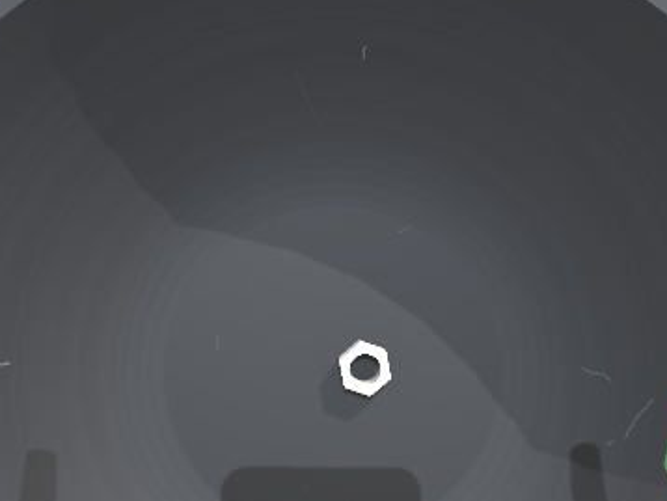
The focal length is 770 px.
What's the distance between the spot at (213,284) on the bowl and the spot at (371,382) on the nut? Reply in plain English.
roughly 3.8 centimetres
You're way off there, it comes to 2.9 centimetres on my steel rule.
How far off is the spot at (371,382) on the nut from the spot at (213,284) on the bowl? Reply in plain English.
2.9 centimetres, going by the figure you gave.
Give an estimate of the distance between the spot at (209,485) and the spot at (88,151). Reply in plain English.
Straight line: 5.4 centimetres.
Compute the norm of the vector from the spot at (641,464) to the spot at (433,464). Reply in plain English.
3.1 centimetres
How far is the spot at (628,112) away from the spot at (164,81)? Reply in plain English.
I get 6.1 centimetres.
